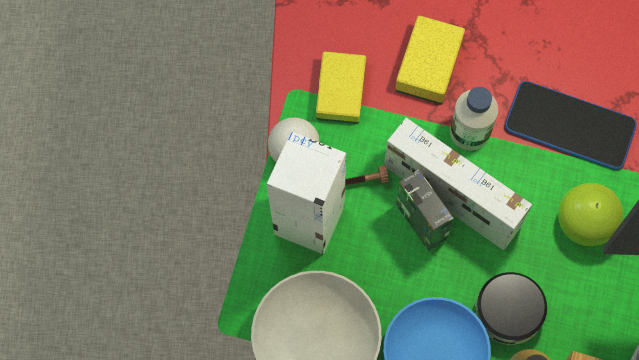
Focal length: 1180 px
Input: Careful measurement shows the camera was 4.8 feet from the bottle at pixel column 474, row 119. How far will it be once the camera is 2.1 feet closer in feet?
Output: 2.7
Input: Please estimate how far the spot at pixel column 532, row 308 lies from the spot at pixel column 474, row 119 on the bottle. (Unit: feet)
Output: 0.8
